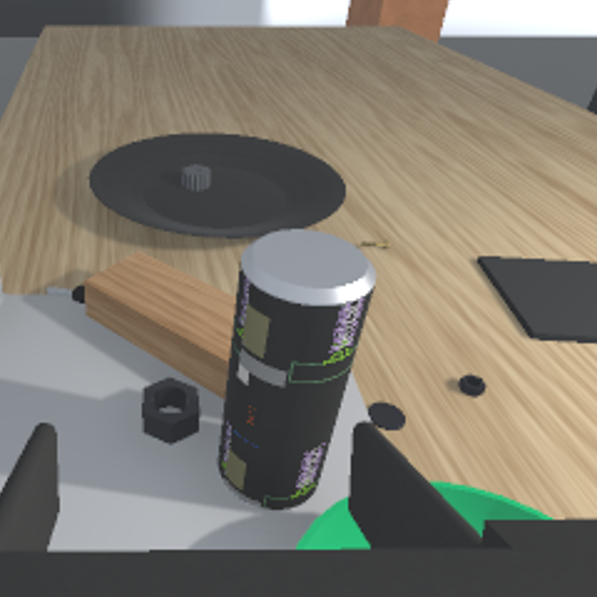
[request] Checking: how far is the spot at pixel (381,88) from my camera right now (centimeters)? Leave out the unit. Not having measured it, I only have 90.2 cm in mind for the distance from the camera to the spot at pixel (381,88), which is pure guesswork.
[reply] 98.6
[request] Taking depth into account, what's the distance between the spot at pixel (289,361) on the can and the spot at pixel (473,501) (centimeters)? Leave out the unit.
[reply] 11.2
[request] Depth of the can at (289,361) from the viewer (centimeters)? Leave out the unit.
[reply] 22.8
